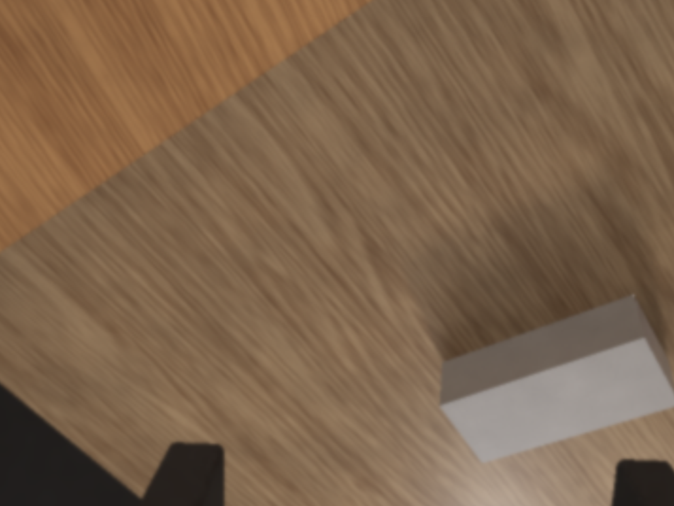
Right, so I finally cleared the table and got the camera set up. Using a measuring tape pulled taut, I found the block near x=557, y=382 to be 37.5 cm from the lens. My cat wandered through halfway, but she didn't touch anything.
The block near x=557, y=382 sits 37.5 cm from the camera.
